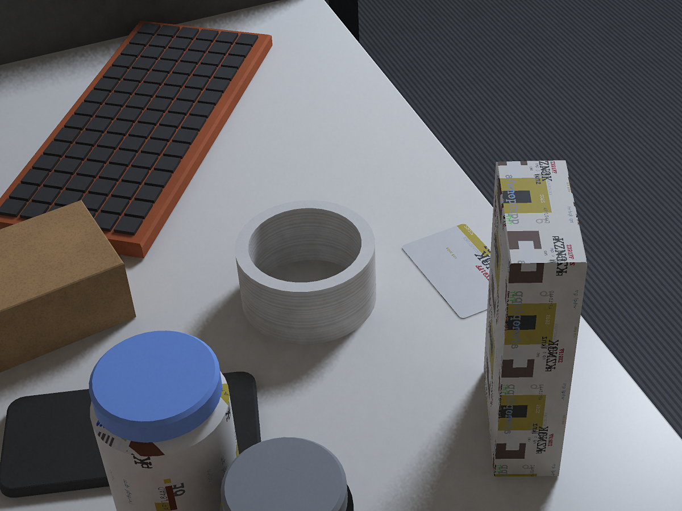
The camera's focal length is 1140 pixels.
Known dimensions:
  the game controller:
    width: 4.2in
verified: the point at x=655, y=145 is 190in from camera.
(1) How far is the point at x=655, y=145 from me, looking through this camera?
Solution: 190in
